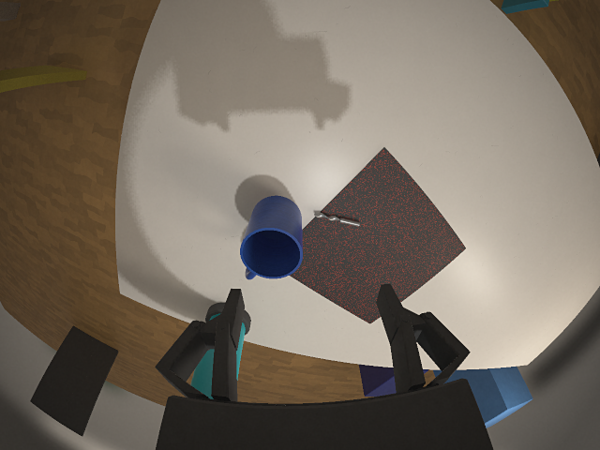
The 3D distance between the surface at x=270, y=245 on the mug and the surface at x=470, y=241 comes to 0.352m.
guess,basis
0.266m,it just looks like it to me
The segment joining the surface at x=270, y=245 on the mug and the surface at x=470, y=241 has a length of 0.352m.
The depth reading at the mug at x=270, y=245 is 0.354m.
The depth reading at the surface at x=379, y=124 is 0.29m.
